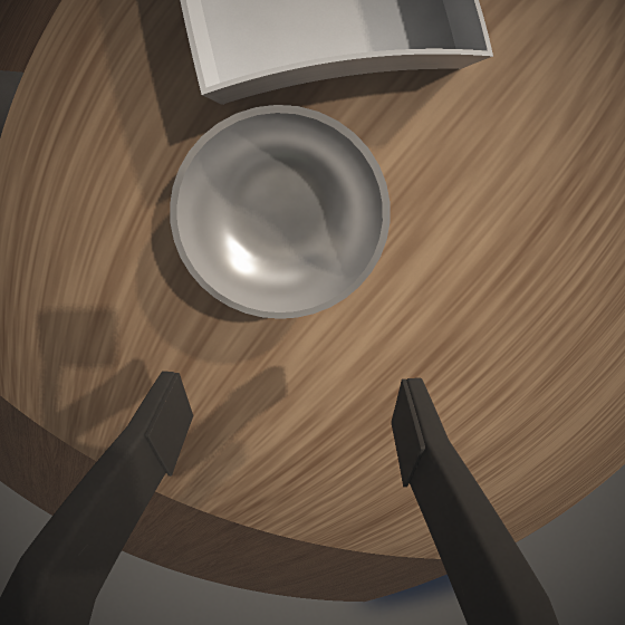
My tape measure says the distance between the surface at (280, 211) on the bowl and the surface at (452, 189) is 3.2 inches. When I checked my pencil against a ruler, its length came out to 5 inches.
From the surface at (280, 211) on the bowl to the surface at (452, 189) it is 3.2 inches.
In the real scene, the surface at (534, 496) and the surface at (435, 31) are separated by 19.3 inches, point to point.
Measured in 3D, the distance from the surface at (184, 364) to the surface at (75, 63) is 7.2 inches.
